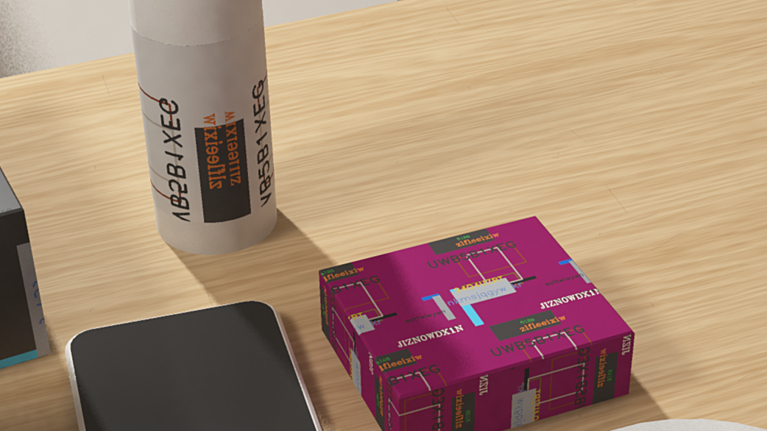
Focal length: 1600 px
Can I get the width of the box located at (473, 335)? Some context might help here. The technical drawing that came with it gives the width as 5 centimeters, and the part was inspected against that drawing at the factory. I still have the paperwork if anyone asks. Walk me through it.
True size = 5.0 cm (given)
There's nothing to calculate: the width is 5.0 cm.
